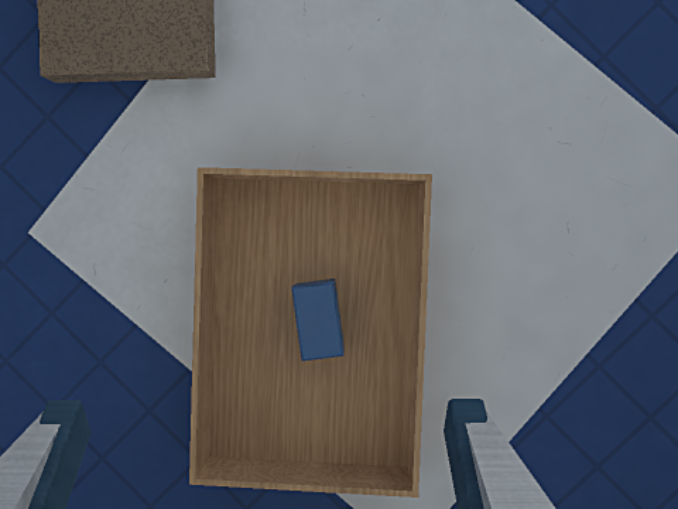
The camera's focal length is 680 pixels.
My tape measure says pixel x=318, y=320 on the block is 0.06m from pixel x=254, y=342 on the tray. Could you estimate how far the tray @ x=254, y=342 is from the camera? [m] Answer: 0.48m
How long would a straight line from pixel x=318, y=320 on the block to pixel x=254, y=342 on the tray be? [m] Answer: 0.06m
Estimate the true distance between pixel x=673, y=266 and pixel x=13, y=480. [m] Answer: 0.46m
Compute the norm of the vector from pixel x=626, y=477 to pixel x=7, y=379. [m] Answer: 0.45m
